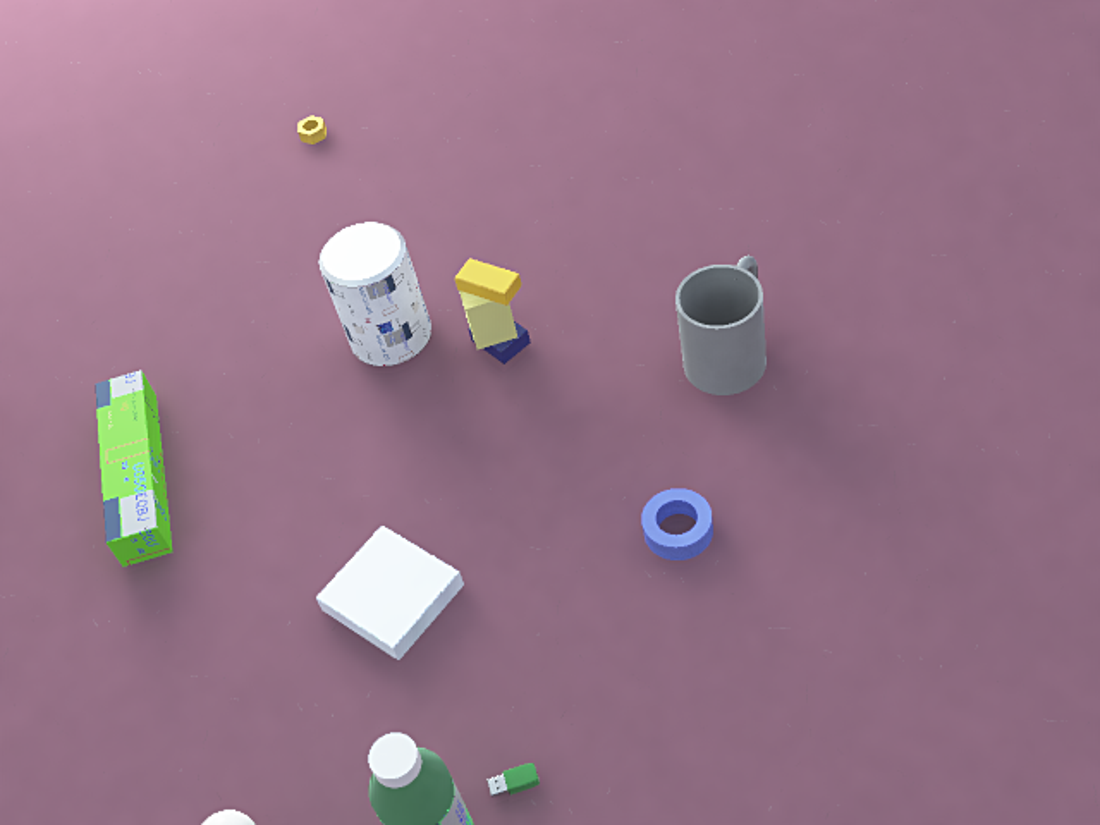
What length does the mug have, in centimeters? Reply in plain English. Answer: close to 10.5 cm
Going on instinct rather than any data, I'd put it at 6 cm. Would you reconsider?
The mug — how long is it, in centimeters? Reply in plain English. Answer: I'd put the mug at 10.5 cm.
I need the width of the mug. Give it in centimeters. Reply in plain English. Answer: I'd say 6.8 cm.
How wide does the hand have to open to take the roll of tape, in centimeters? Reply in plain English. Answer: My estimate is 5.3 cm.
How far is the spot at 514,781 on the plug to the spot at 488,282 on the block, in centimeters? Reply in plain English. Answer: roughly 41.1 cm
